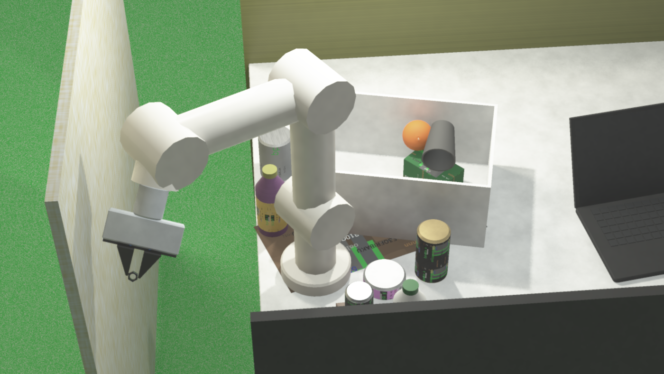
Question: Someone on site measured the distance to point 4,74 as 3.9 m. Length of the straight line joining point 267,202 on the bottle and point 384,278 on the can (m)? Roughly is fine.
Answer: It comes to 0.3 m.

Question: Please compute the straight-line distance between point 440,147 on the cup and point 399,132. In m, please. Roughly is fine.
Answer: 0.2 m

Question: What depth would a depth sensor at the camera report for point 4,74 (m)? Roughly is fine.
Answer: It's 3.9 m away.

